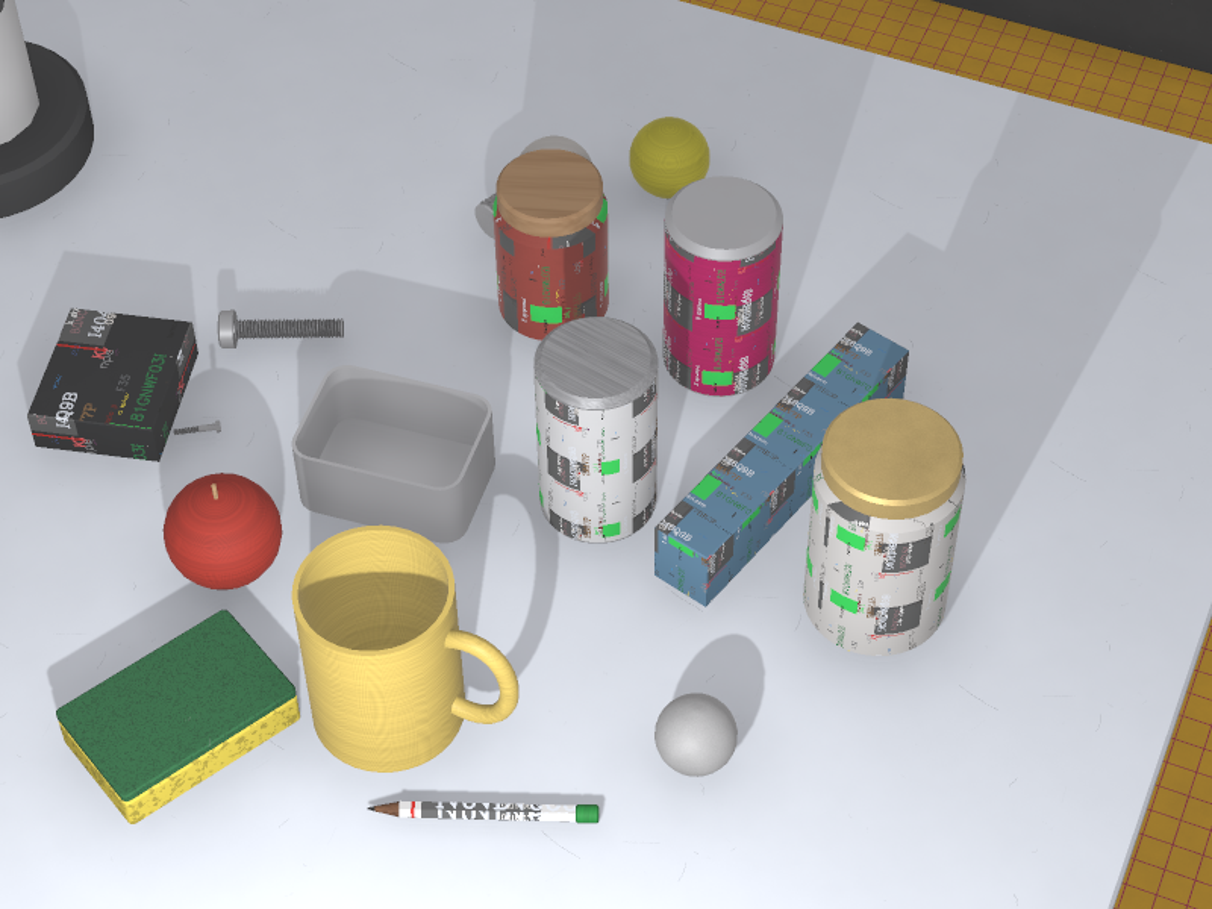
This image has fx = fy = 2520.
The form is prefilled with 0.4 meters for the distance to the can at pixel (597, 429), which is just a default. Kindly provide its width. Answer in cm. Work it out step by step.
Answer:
Depth ≈ 135.2 cm
Edge pixels: (537, 430), (656, 430)
Apparent span = 656 - 537 = 119 px
True span = depth * apparent span / focal length = 135.2 * 119 / 2520 = 6.4 cm
